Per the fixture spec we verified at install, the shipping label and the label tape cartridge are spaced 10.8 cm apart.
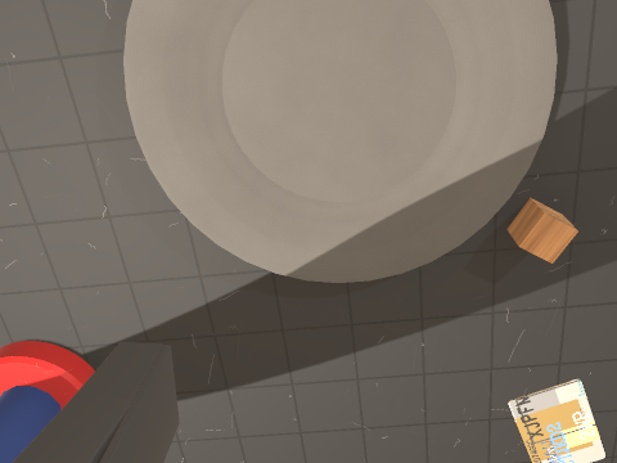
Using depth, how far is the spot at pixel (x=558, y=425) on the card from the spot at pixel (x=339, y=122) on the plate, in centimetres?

Around 28.4 cm.

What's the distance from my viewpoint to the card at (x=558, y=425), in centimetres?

Around 39.1 cm.

